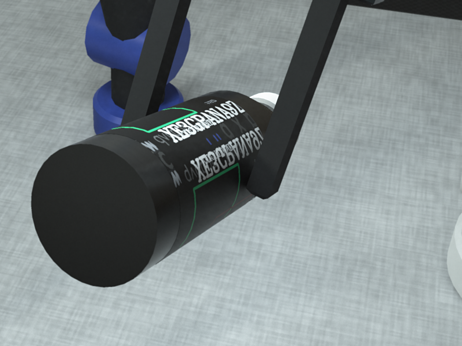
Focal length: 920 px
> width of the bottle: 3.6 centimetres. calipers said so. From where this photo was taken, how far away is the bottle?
It's 22 centimetres away.
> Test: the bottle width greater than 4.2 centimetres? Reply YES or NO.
NO
